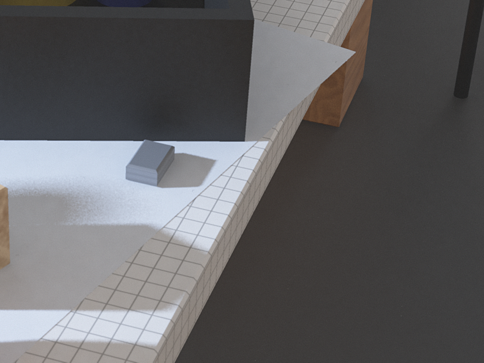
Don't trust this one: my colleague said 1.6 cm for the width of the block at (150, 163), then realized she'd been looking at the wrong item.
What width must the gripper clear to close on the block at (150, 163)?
About 1.9 cm

